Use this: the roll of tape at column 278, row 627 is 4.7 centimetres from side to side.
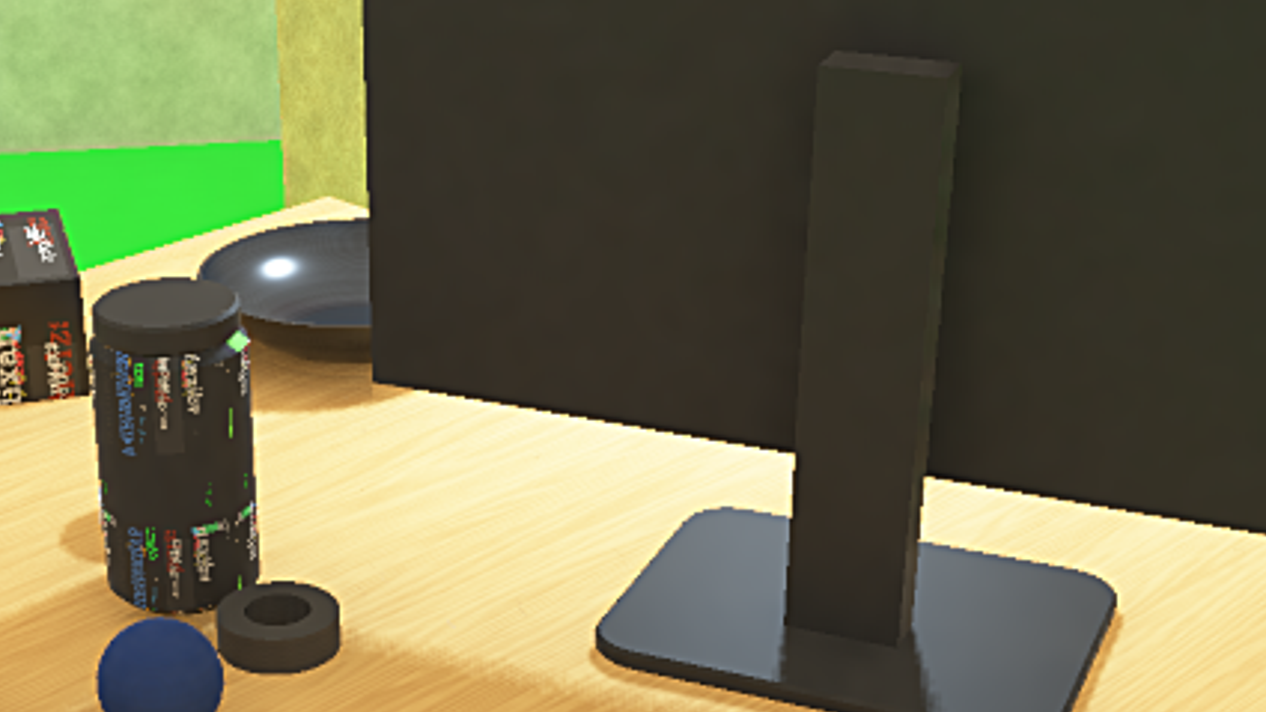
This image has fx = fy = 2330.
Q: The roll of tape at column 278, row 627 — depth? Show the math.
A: True span = 4.7 cm (as stated)
Edges: (218, 628), (338, 628)
Span in pixels = 338 - 218 = 120 px
Distance = focal length * true span / span in pixels = 2330 * 4.7 / 120 = 91.3 cm
